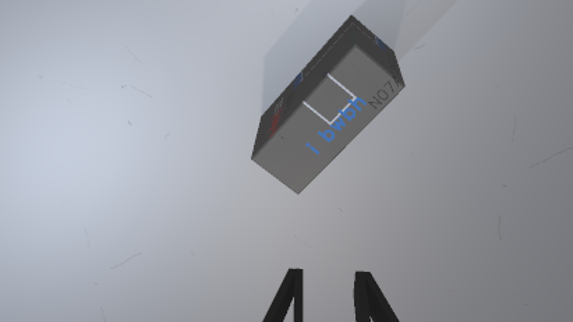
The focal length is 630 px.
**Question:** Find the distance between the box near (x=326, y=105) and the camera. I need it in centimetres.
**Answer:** Depth: 27.5 centimetres.

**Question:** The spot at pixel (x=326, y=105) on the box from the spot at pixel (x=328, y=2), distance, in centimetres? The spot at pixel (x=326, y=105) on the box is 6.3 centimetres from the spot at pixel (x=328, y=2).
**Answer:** According to the information above, 6.3 centimetres.

